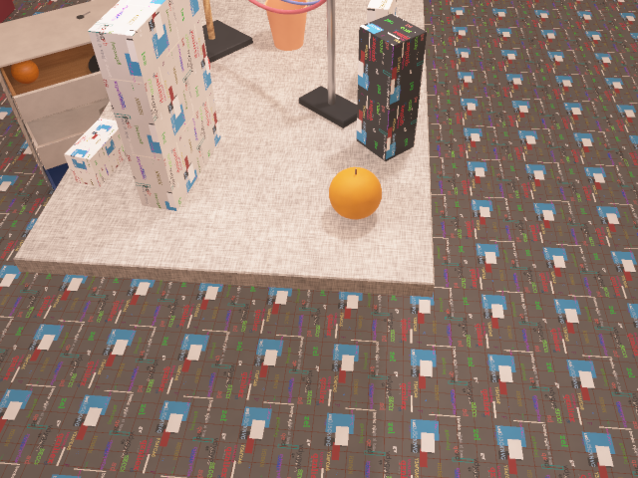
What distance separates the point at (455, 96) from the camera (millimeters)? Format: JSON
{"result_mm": 2533}

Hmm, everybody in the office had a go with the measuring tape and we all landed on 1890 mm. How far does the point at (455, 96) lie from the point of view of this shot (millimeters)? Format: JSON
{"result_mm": 1890}

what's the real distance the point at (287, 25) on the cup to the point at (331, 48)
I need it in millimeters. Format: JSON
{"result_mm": 179}

